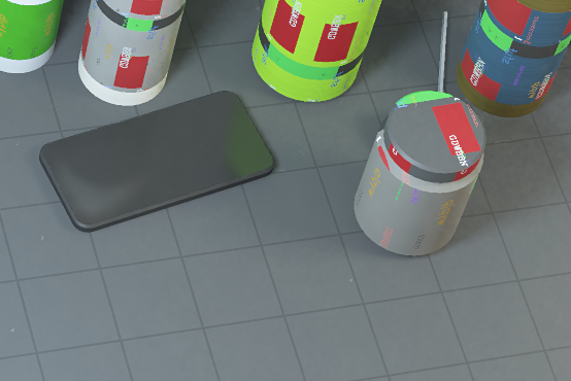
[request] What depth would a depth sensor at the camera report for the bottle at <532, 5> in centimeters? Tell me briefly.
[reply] Around 187 centimetres.
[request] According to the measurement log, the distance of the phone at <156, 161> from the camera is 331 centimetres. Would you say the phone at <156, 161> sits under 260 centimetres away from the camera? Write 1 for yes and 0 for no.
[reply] 0
